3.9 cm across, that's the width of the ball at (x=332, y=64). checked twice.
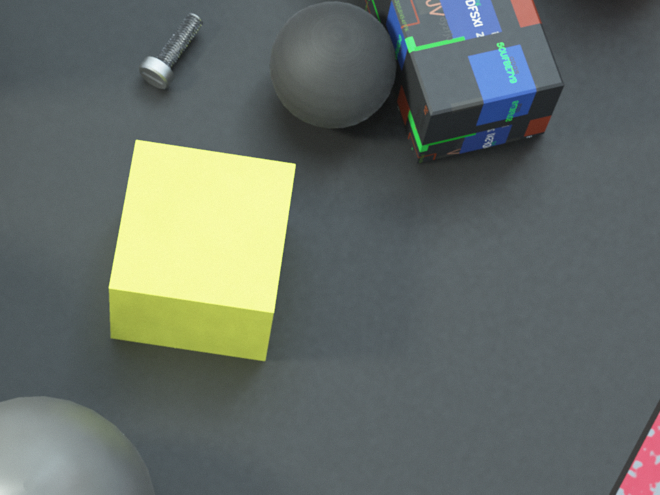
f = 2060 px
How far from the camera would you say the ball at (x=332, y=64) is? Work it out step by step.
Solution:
Actual span = 3.9 cm (from the question)
Endpoints: (288, 20), (377, 109)
Span in pixels = sqrt((377 - 288)^2 + (109 - 20)^2) = 126 px
Depth = focal length * actual span / span in pixels = 2060 * 3.9 / 126 = 63.8 cm
